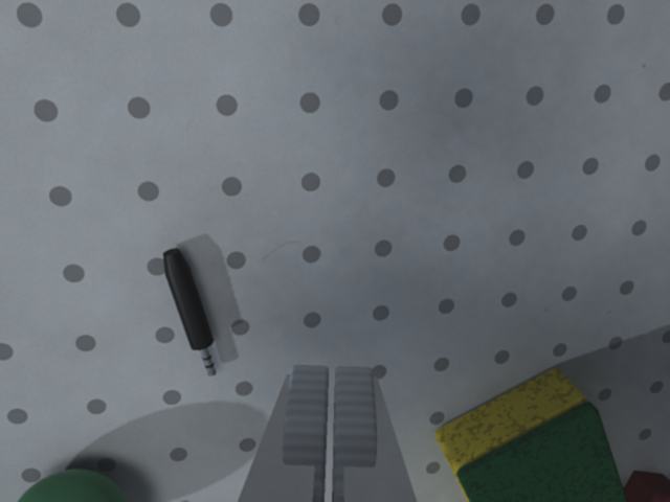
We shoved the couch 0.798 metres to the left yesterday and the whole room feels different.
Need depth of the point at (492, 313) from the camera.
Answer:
Close to 0.255 metres.
